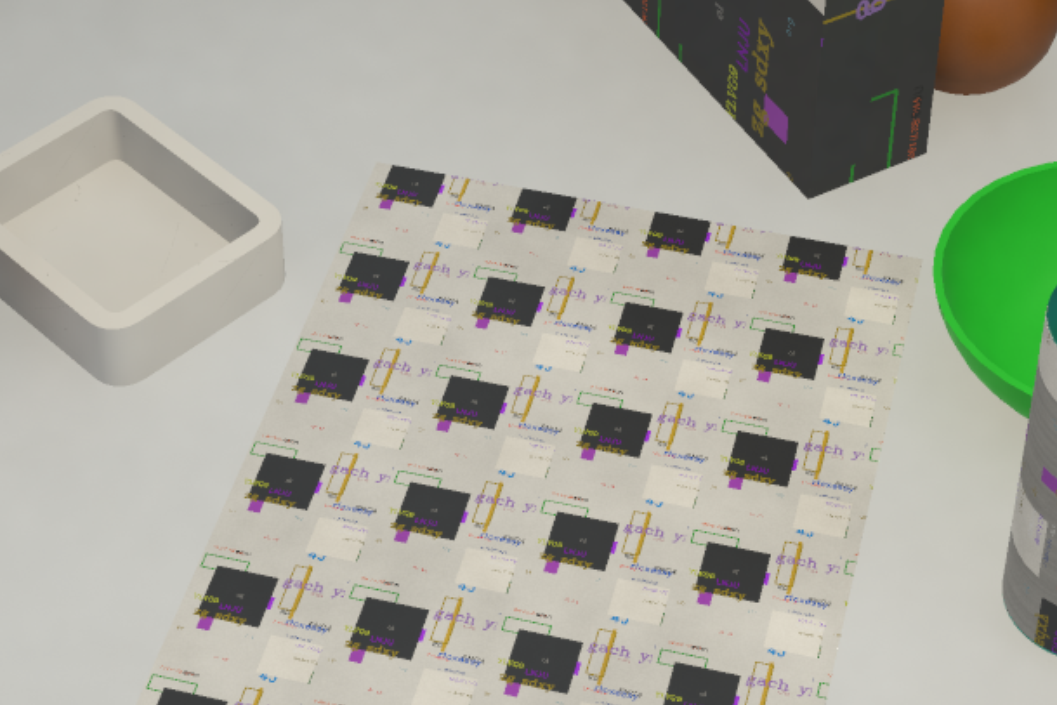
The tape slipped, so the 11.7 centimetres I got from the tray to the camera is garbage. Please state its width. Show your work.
Distance ≈ 105.7 cm
Edge pixels: (10, 305), (221, 167)
Apparent size = √((221 - 10)² + (305 - 167)²) = 252 px
Focal length ≈ 2910 px
True size = distance · apparent size / focal length = 105.7 · 252 / 2910 = 9.2 cm
